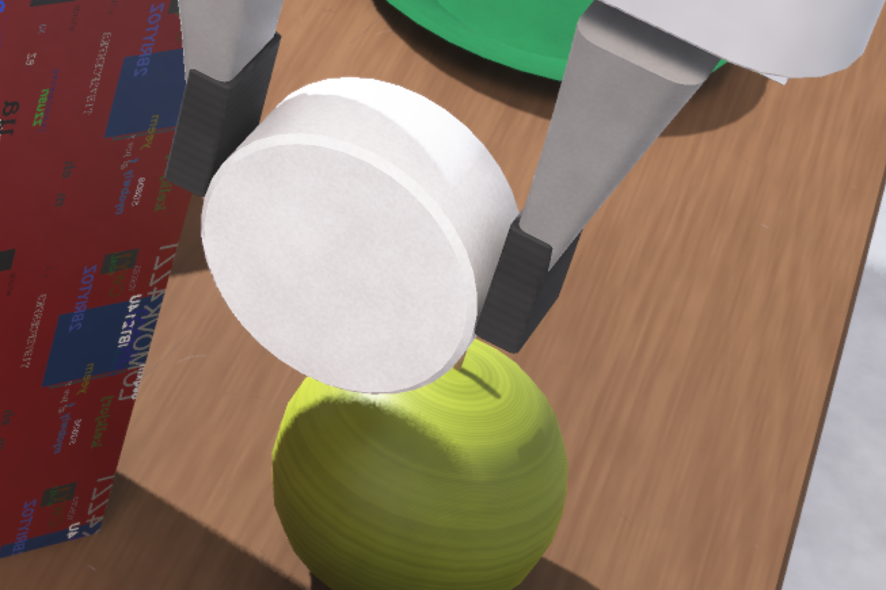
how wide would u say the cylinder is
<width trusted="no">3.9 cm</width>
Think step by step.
Distance from the camera ≈ 51.8 cm
Edge pixels: (244, 140), (475, 325)
Apparent size = √((475 − 244)² + (325 − 140)²) = 296 px
Focal length ≈ 3050 px
Physical size = distance from the camera × apparent size / focal length = 51.8 × 296 / 3050 = 5.0 cm
